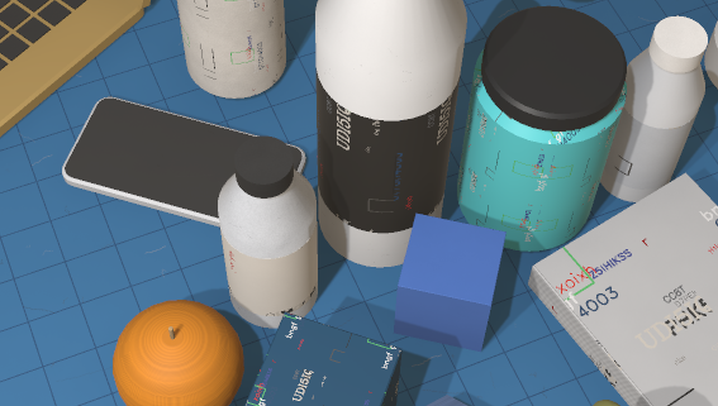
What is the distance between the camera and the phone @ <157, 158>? 0.819 m.
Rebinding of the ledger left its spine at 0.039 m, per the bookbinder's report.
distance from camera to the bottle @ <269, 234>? 0.682 m.
